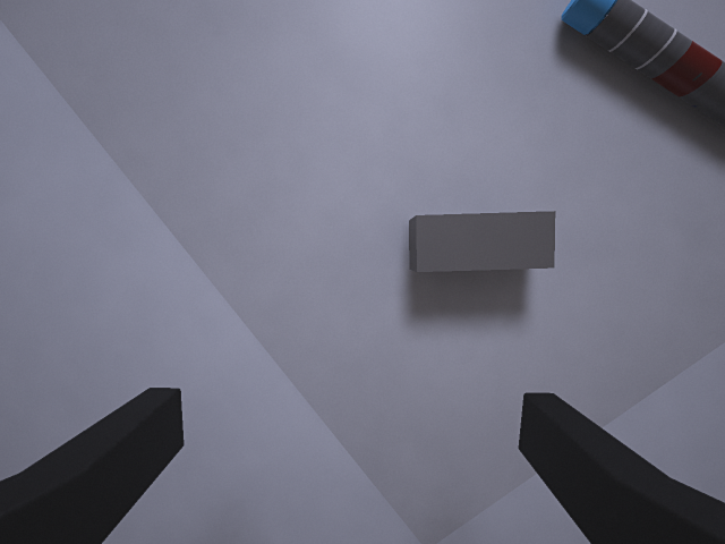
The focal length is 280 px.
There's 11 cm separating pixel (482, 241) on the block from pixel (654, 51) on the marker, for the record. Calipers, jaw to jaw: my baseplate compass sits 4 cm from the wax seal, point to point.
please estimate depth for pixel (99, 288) About 14 cm
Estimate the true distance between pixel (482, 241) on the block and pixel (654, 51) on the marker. 11 cm
